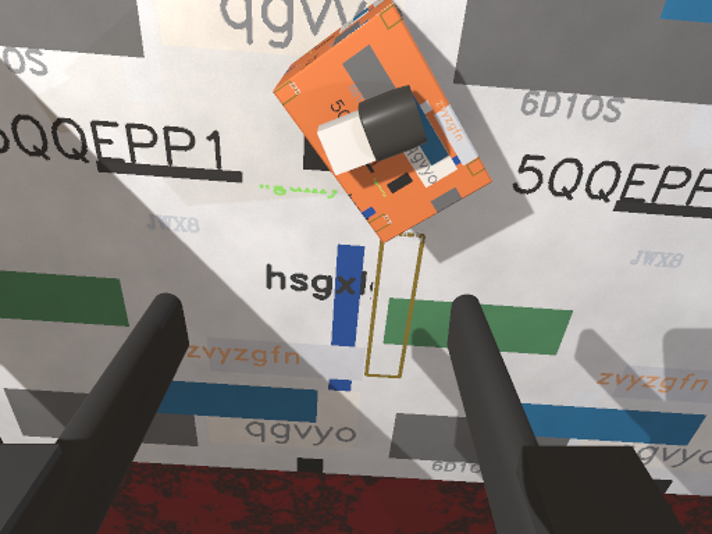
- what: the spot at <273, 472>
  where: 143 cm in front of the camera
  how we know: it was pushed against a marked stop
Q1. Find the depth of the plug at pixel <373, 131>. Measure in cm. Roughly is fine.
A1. 15

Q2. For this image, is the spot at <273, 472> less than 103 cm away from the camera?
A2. no

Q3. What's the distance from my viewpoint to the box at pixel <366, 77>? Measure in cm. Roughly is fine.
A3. 16

